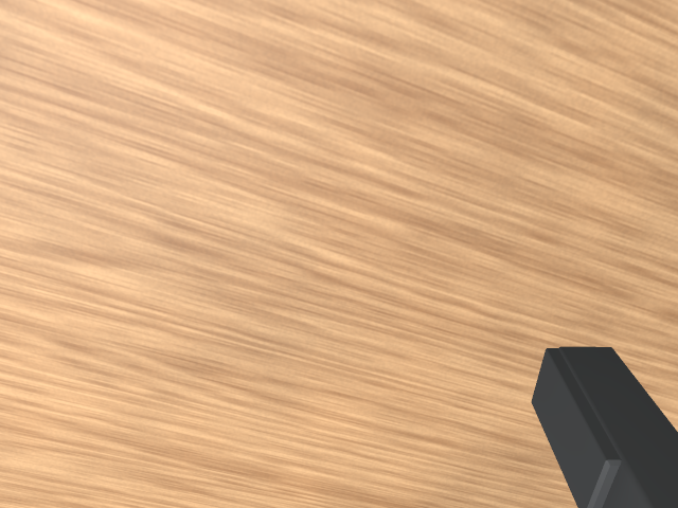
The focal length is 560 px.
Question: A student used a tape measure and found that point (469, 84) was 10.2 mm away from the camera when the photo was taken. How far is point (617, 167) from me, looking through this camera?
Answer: Around 11.1 cm.

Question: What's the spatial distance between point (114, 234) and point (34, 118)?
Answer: Around 2.6 cm.

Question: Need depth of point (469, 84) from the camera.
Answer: 10.2 mm can't be right. It looks like about 10.2 cm.

